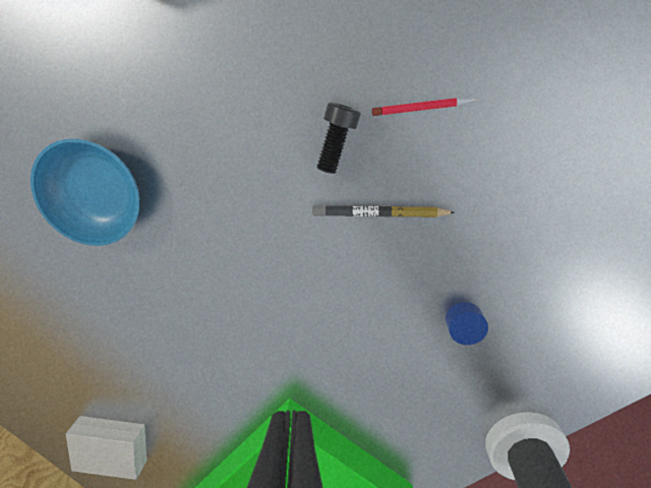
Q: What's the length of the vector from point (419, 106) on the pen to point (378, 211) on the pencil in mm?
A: Around 103 mm.
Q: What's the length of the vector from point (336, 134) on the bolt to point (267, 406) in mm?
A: Around 338 mm.
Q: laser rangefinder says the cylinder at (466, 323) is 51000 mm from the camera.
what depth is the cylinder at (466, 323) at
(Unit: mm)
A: It looks closer to 442 mm, so I'd double-check that 51000 mm.
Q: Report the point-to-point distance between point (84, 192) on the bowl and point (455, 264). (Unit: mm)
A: Around 383 mm.
